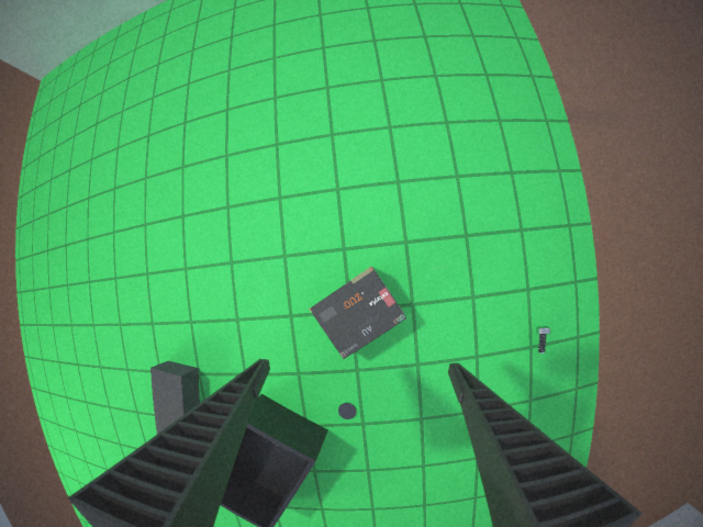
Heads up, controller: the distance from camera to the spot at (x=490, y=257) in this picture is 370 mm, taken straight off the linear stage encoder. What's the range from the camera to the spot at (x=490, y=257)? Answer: 370 mm.
